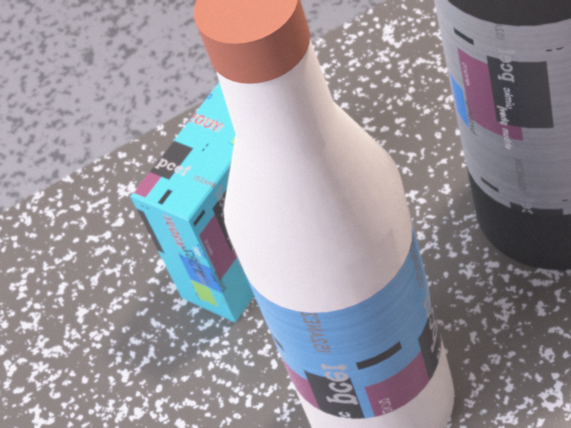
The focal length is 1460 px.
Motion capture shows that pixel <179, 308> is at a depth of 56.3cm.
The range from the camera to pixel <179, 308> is 56.3cm.
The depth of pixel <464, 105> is 48.6cm.
